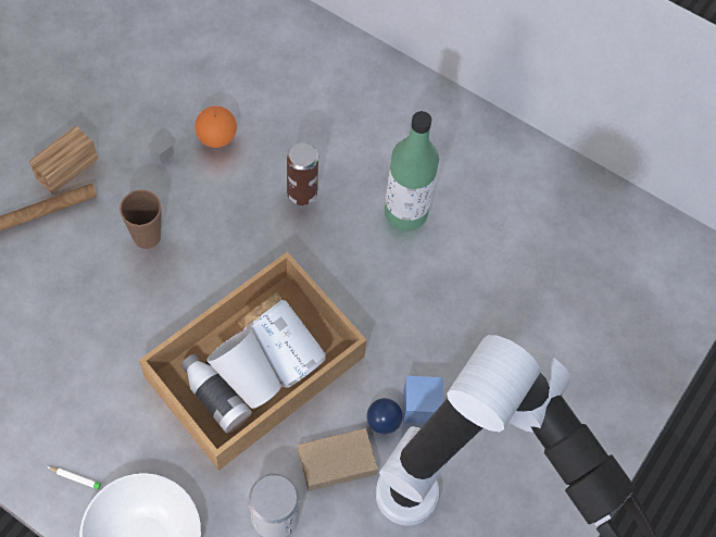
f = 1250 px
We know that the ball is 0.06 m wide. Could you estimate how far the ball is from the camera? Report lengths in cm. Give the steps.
Physical span = 6.0 cm (as stated)
Edge pixels: (372, 403), (397, 429)
Apparent span = √((397 - 372)² + (429 - 403)²) = 36 px
Depth = focal length × physical span / apparent span = 1250 × 6.0 / 36 = 208.3 cm
